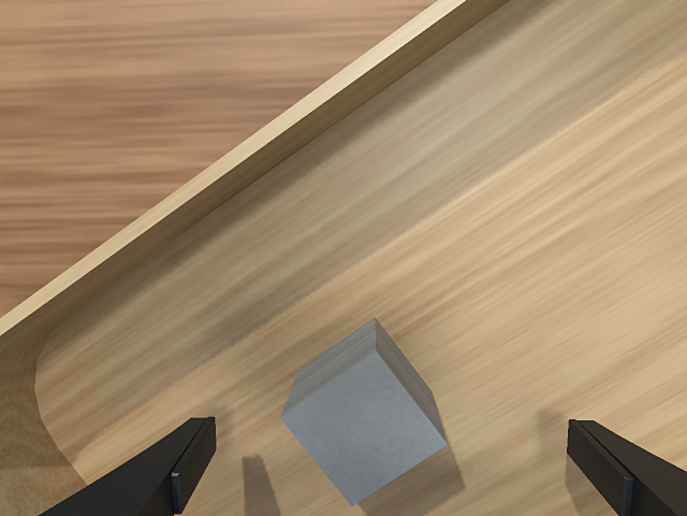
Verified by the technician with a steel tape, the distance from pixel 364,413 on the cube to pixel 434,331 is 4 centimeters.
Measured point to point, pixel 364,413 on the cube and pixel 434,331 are 4 centimeters apart.
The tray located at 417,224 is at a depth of 15 centimeters.
